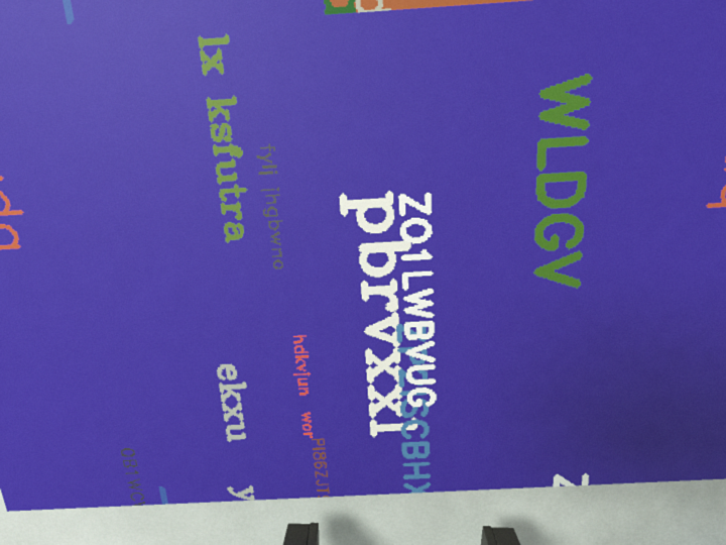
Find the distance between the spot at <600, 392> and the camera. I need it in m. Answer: 0.106 m
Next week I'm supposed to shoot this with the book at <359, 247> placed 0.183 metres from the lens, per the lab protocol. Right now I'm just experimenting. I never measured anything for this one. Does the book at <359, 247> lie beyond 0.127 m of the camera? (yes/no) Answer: no
